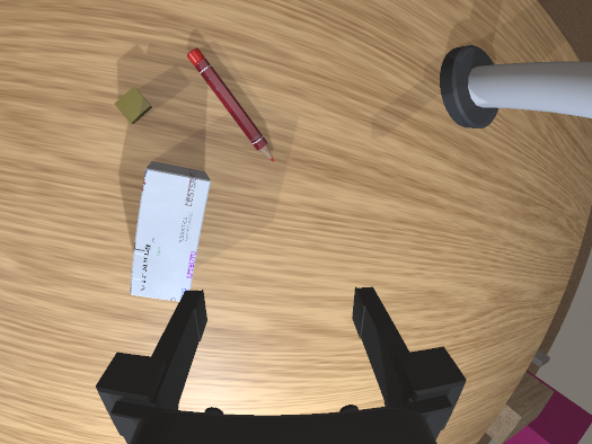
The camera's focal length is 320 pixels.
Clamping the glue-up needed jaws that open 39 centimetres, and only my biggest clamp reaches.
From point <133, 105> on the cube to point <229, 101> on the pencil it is 6.6 centimetres.
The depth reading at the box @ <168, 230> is 18 centimetres.
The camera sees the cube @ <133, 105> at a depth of 17.5 centimetres.
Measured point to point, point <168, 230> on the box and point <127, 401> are 12 centimetres apart.
